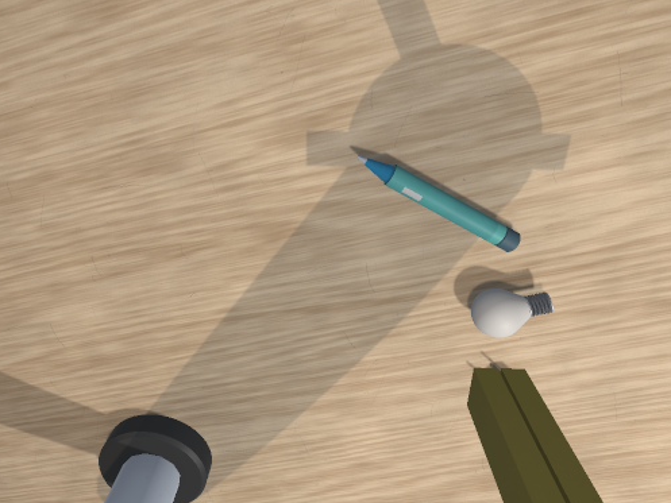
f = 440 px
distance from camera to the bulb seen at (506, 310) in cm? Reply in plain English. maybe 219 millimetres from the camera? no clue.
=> Approximately 27.9 centimetres.
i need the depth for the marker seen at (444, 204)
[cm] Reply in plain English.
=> Looks like 26.3 centimetres.
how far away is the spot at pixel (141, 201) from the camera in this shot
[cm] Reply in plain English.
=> Estimated at 27.8 centimetres.
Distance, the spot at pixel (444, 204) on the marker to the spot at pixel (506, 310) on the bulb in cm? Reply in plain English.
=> About 7.7 centimetres.
